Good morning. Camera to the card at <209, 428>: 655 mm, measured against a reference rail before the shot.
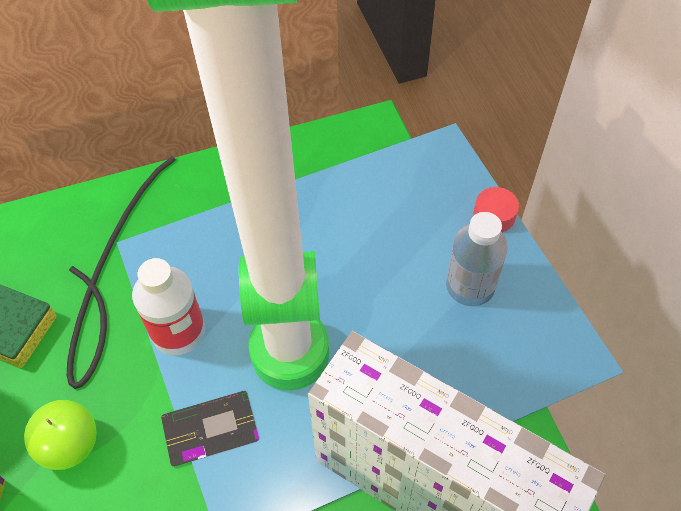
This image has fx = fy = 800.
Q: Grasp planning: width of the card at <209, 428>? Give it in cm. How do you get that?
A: Depth ≈ 65.5 cm (your figure)
Edges: (201, 403), (216, 453)
Apparent span = √((216 − 201)² + (453 − 403)²) = 52 px
Physical span = depth × apparent span ÷ focal length = 65.5 × 52 ÷ 800 = 4.3 cm
